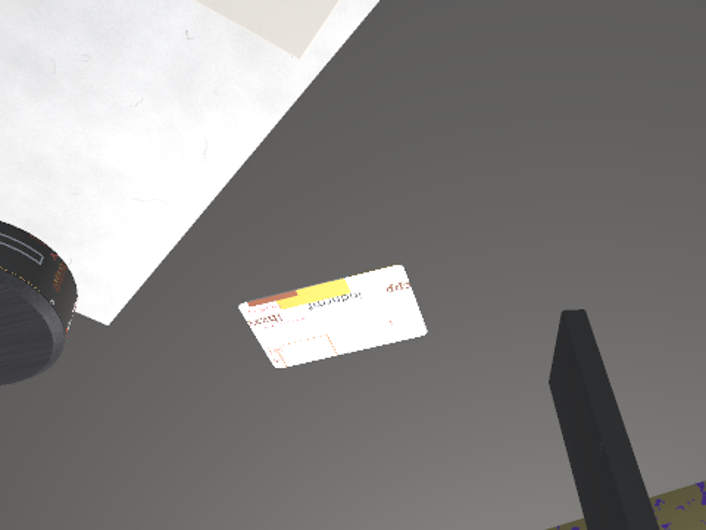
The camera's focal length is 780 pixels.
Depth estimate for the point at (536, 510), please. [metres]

about 0.545m

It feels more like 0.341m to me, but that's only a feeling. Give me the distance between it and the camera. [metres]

about 0.545m

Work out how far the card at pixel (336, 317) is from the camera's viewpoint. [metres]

about 0.401m

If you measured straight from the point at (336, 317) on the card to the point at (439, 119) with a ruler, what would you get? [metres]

about 0.125m

